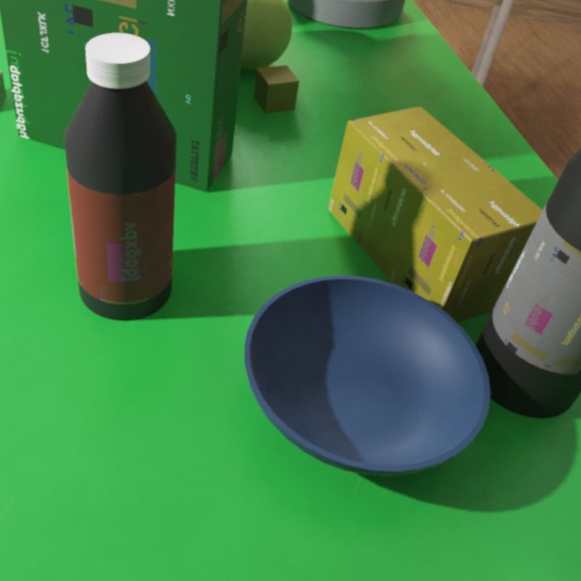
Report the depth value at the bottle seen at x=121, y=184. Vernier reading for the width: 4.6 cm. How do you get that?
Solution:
Real size ≈ 4.6 cm, as given
Edges: (67, 177), (175, 177)
Apparent size = 175 − 67 = 108 px
Focal length ≈ 700 px
Distance = focal length × real size ÷ apparent size = 700 × 4.6 ÷ 108 = 29.8 cm
